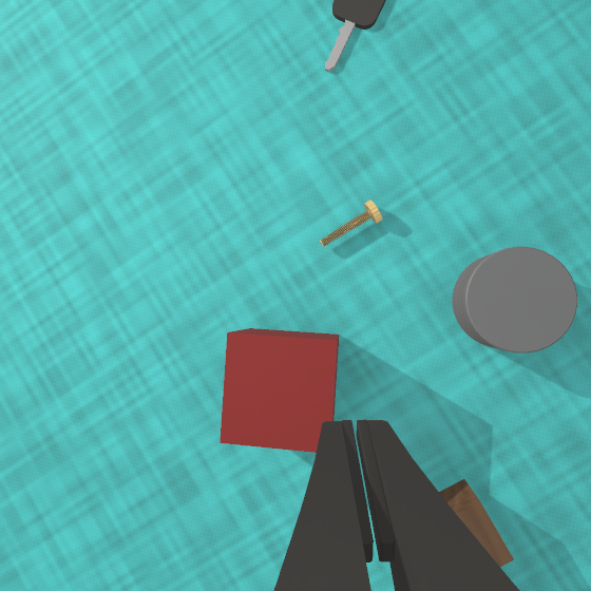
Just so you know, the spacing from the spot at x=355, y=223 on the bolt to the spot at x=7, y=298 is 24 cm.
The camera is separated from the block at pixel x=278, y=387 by 22.9 cm.
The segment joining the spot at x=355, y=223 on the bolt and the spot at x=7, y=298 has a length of 24 cm.
